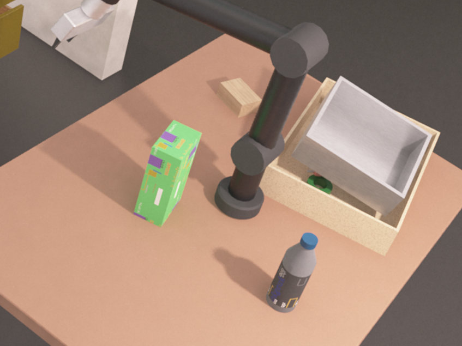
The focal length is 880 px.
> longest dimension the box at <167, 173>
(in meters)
0.2 m.
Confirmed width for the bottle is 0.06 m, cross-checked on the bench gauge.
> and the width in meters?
0.06 m.
